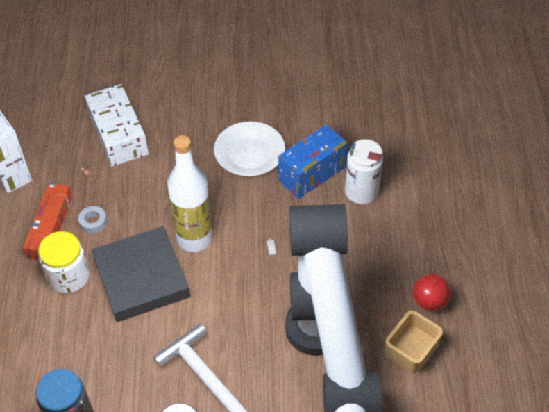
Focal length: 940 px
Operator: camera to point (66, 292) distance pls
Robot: 1.86 meters
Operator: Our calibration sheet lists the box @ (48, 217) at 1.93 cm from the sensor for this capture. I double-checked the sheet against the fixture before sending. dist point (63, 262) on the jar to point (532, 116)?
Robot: 1.09 meters
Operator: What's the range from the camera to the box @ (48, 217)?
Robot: Roughly 1.93 meters. The 1.93 cm figure must have the wrong number or unit.
